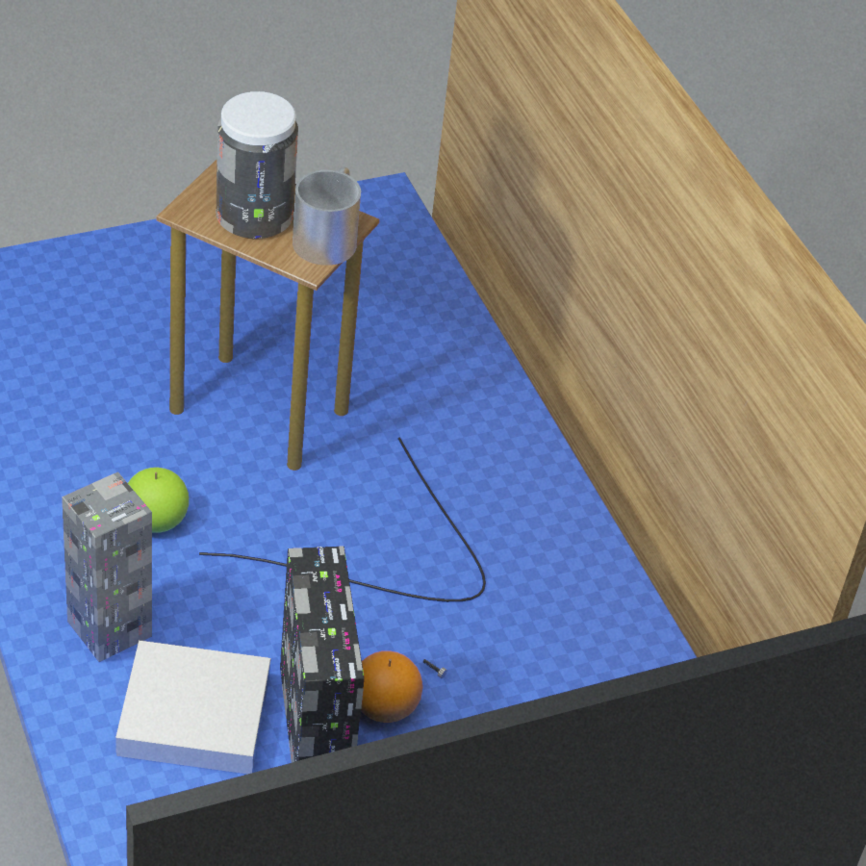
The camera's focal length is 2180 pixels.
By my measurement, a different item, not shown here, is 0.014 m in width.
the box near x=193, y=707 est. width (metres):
0.15
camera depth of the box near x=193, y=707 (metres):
2.34
